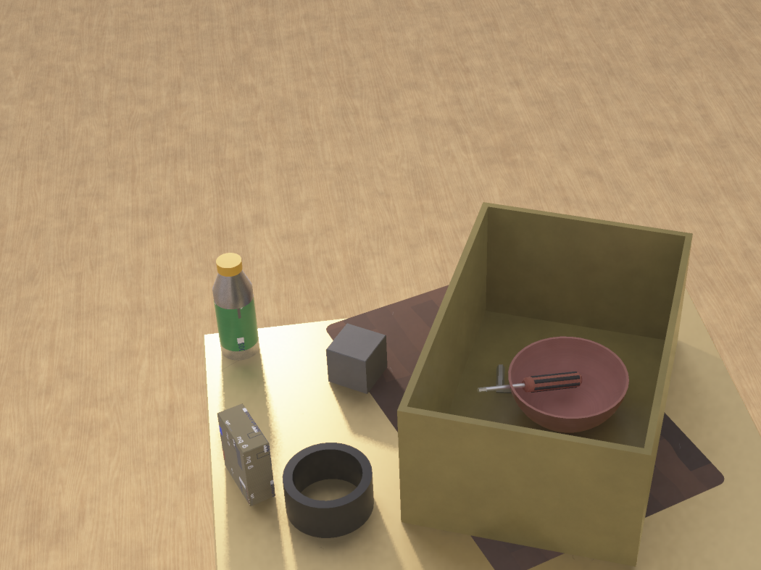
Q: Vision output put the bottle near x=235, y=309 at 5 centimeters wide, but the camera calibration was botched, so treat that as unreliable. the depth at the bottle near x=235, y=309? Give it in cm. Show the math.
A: True span ≈ 4.6 cm
Edge pixels: (215, 309), (253, 304)
Span in pixels = √((253 - 215)² + (309 - 304)²) = 38 px
Focal length ≈ 1320 px
Depth = focal length · true span / span in pixels = 1320 · 4.6 / 38 = 159.8 cm
